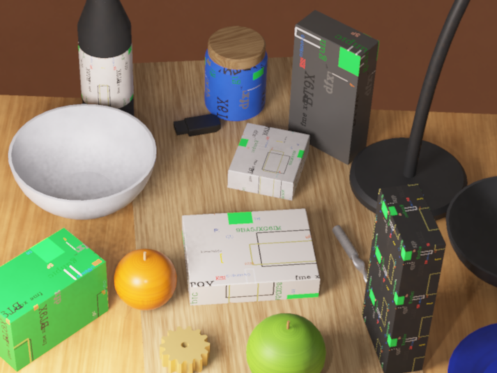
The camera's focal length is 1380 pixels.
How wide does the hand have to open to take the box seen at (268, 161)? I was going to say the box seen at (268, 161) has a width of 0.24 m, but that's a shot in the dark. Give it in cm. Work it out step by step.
Distance ≈ 156.0 cm
Edges: (235, 154), (302, 168)
Apparent span = √((302 - 235)² + (168 - 154)²) = 68 px
True span = distance · apparent span / focal length = 156.0 · 68 / 1380 = 7.7 cm
